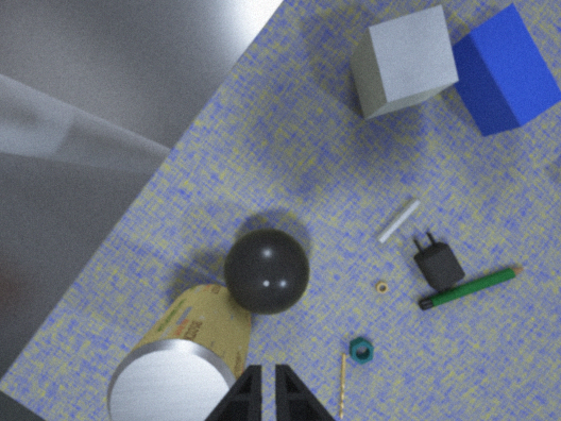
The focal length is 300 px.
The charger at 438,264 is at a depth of 0.252 metres.
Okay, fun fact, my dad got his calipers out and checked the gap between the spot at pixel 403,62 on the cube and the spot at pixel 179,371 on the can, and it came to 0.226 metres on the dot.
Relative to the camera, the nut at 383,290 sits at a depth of 0.256 metres.
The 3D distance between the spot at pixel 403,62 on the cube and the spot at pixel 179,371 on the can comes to 0.226 metres.
